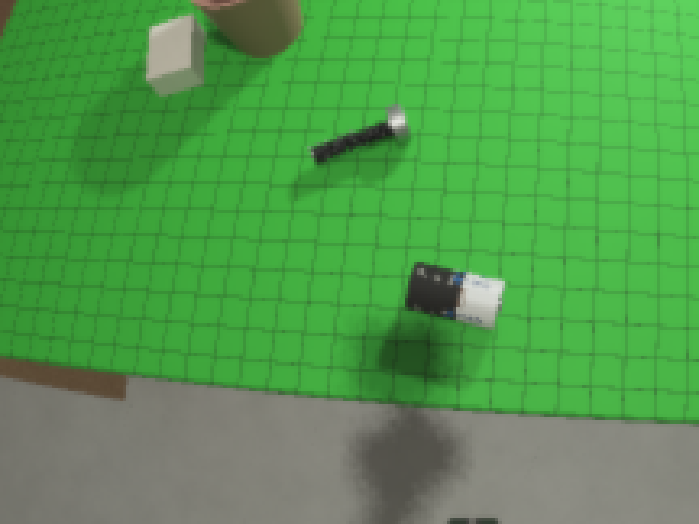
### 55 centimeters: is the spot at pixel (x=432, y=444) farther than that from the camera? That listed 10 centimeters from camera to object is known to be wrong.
yes

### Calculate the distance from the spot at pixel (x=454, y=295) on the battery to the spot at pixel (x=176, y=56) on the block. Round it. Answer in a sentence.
The segment joining the spot at pixel (x=454, y=295) on the battery and the spot at pixel (x=176, y=56) on the block has a length of 31 centimeters.

